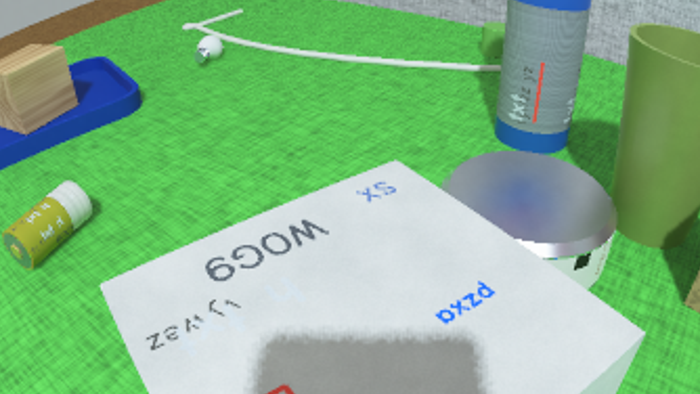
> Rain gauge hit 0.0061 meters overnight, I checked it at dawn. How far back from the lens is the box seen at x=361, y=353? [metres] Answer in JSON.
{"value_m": 0.143}
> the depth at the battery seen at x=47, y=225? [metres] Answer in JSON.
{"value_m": 0.268}
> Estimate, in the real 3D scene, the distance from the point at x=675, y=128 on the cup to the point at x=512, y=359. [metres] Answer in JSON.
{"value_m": 0.154}
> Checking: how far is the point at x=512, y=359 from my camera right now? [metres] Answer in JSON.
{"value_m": 0.139}
